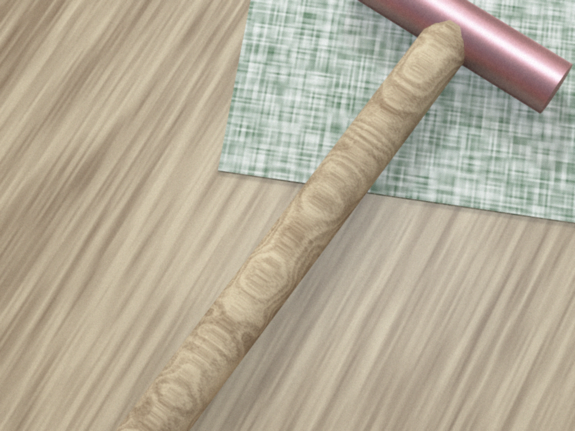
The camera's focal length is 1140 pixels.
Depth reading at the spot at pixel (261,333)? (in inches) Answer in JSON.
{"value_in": 19.3}
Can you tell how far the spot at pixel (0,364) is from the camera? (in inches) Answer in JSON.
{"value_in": 19.8}
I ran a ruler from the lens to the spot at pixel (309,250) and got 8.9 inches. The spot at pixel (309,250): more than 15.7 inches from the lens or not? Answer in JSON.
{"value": false}
